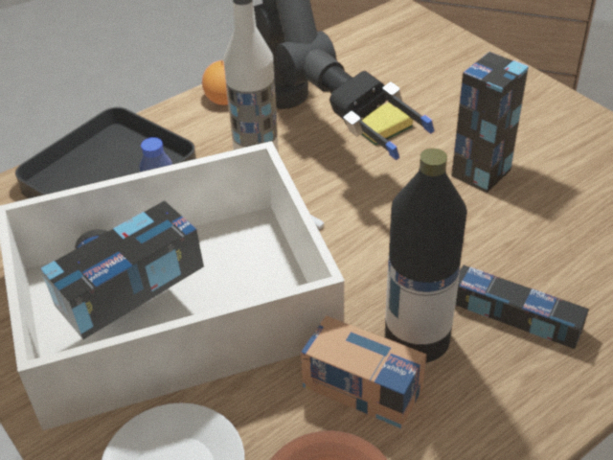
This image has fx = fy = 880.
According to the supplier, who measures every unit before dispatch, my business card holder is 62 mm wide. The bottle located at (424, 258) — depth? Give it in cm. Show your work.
Real size: about 8.6 cm
Edge pixels: (389, 249), (461, 259)
Size in pixels = sqrt((461 - 389)^2 + (259 - 249)^2) = 73 px
Distance = focal length * real size / size in pixels = 880 * 8.6 / 73 = 103.7 cm
